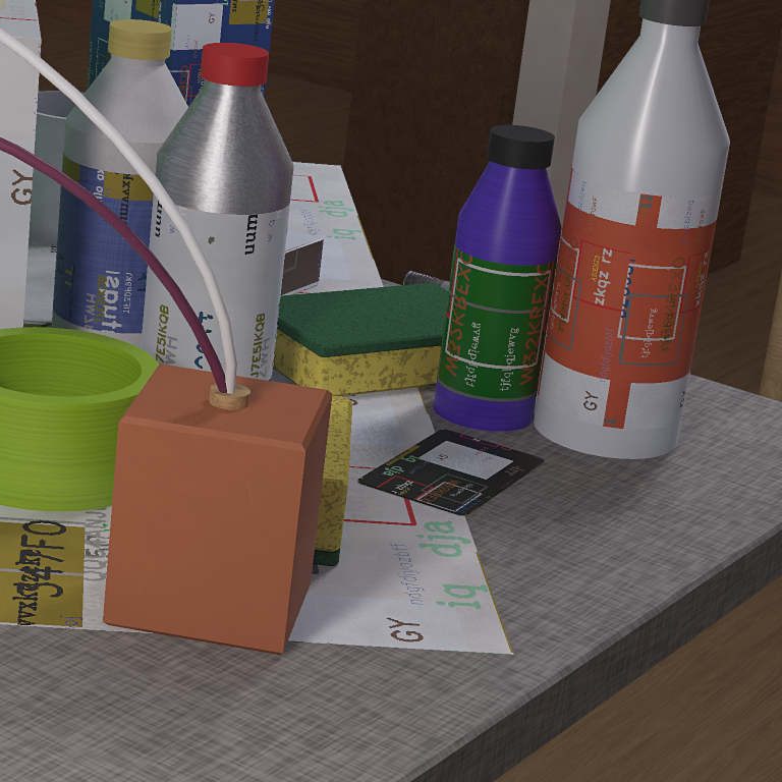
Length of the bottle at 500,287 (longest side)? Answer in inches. 5.7 inches
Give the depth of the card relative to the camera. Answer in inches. 39.8 inches
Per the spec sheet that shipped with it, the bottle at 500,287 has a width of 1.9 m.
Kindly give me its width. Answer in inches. About 1.9 inches, going by the photo. Is 1.9 m a typo?
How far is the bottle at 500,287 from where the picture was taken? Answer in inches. 41 inches
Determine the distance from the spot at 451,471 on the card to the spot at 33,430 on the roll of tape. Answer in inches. 8 inches
